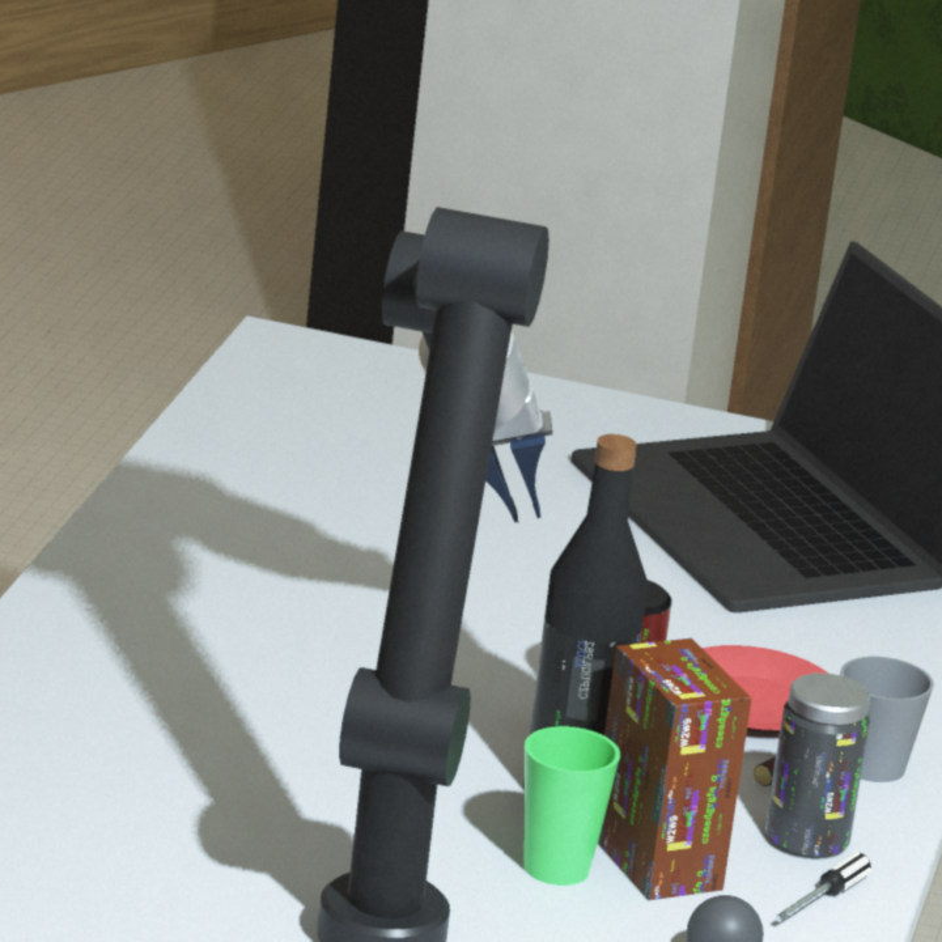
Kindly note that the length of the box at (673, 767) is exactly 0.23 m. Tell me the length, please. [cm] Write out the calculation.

Real size: about 23.0 cm (from the question)
There's nothing to calculate: the length is 23.0 cm.
